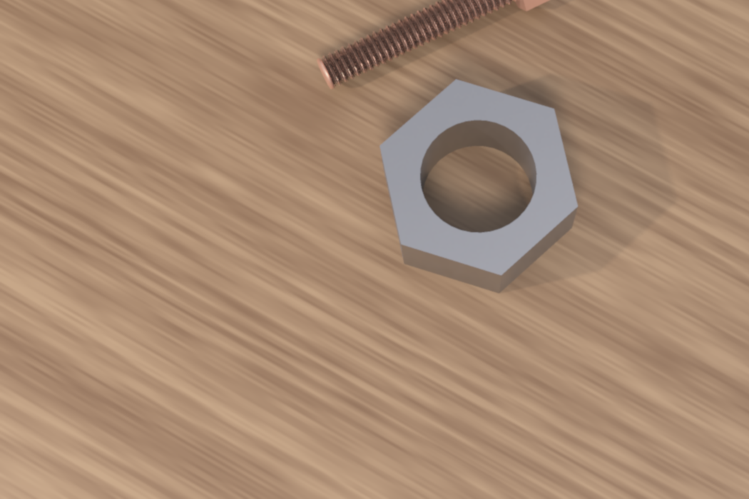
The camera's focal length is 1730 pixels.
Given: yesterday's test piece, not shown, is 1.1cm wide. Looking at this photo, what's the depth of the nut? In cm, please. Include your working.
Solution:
Physical span ~ 3.9 cm
Endpoints: (392, 204), (568, 166)
Span in pixels = sqrt((568 - 392)**2 + (204 - 166)**2) = 180 px
Distance from the camera = focal length * physical span / span in pixels = 1730 * 3.9 / 180 = 37.5 cm
